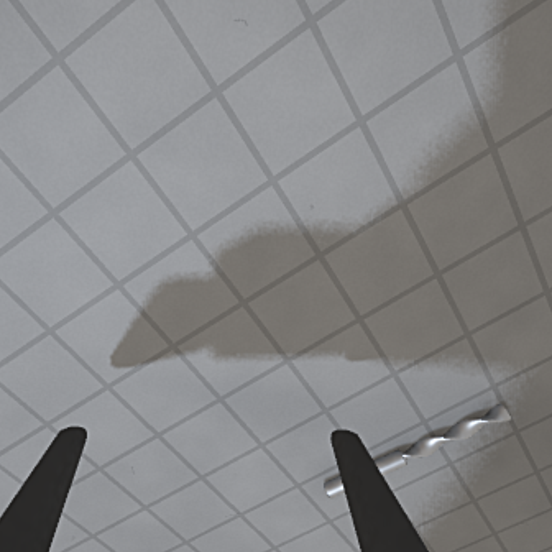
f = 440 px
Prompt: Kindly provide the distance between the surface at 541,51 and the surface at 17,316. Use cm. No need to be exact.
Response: ~15 centimeters

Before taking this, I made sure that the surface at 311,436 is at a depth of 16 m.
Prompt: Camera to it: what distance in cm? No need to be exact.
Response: 16 m can't be right. It looks like about 16 centimeters.

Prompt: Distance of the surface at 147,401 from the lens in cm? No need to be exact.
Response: ~14 centimeters

